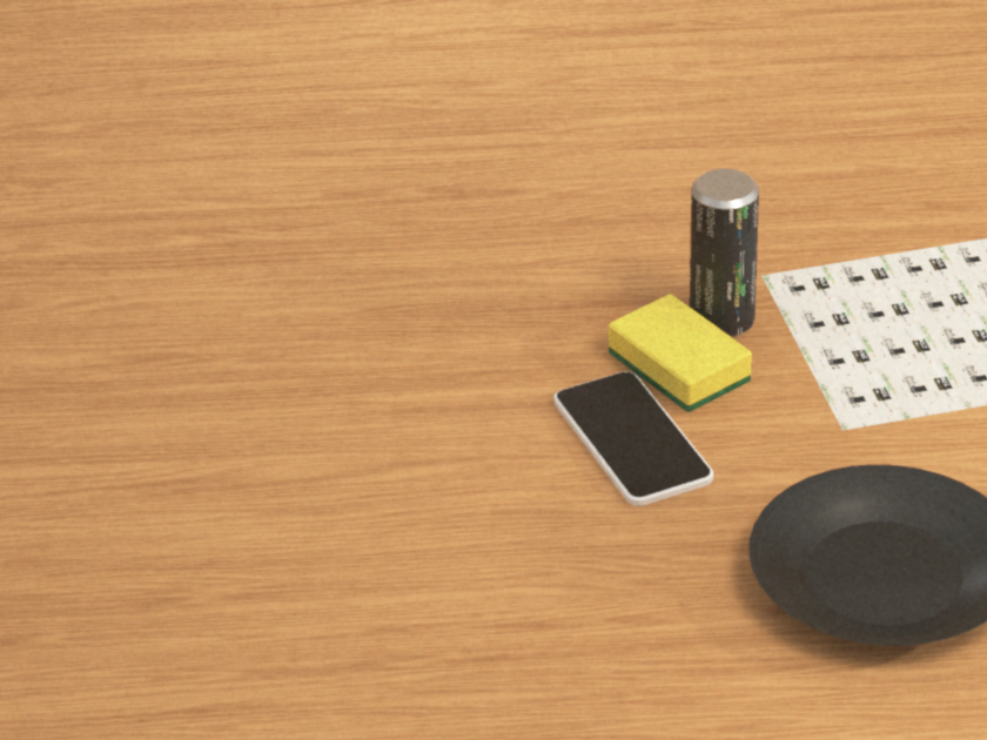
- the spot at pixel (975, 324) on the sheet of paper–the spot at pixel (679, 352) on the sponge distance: 0.25 m
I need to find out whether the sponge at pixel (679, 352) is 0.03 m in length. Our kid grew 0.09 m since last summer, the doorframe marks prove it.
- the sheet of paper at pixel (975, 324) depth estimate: 2.51 m
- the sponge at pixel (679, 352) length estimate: 0.11 m
